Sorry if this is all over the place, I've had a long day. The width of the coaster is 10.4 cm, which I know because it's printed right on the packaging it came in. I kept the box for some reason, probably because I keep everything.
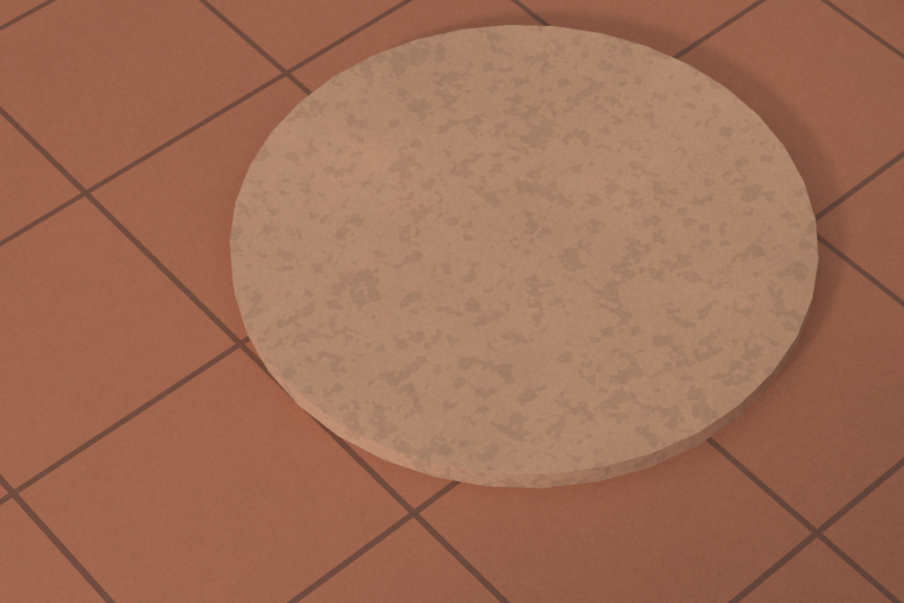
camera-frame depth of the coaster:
38.4 cm
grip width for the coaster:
10.4 cm
